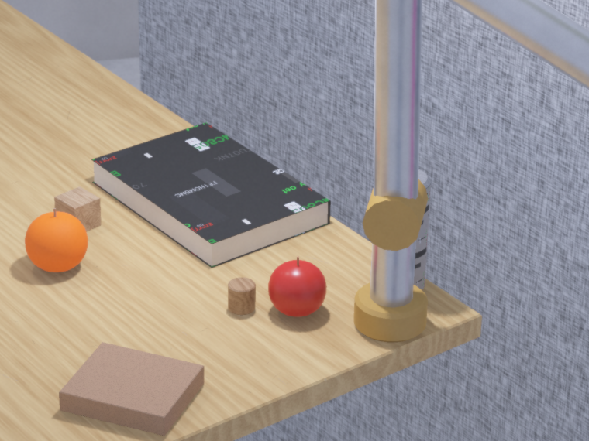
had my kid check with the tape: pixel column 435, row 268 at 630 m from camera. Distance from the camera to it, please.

About 2.64 m, going by the photo. Is 630 m a typo?

